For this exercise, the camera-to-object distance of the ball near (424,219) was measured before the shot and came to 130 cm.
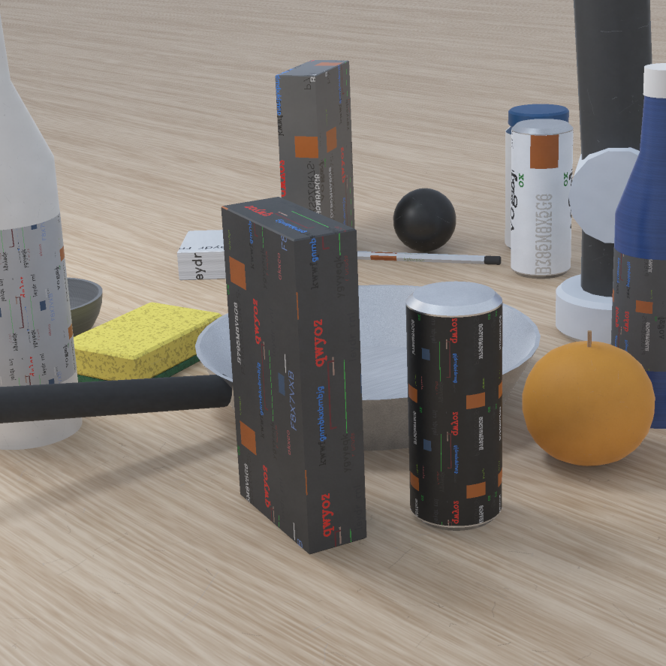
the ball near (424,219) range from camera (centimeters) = 130
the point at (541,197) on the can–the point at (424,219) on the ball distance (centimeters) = 13.1
